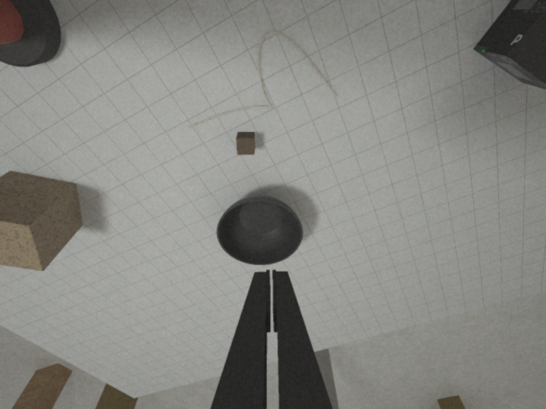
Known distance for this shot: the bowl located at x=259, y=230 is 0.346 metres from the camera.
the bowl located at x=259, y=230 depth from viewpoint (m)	0.346
